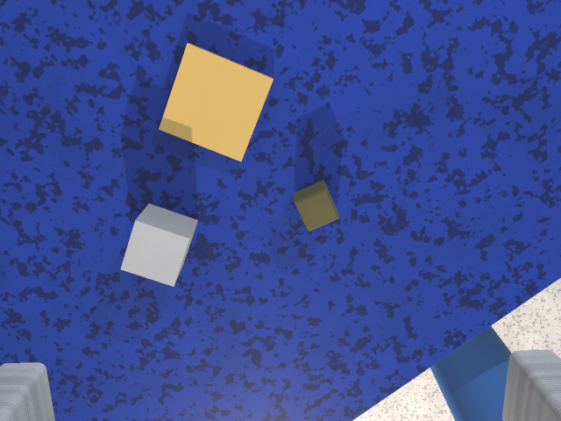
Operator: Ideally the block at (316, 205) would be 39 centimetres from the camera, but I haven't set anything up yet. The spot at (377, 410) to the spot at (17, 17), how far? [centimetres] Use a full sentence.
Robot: The Euclidean distance from the spot at (377, 410) to the spot at (17, 17) measures 111 centimetres.
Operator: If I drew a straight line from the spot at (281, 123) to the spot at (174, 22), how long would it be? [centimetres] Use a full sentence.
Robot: The spot at (281, 123) and the spot at (174, 22) are 8 centimetres apart.
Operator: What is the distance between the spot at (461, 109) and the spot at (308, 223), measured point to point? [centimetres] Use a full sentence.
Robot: The vector from the spot at (461, 109) to the spot at (308, 223) has a length of 12 centimetres.
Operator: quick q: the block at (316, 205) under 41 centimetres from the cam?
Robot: Yes
